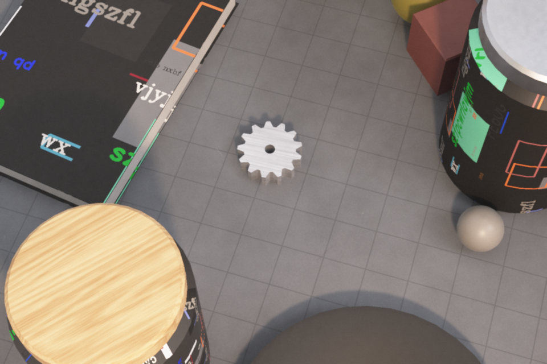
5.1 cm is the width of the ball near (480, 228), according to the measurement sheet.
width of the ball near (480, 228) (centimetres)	5.1
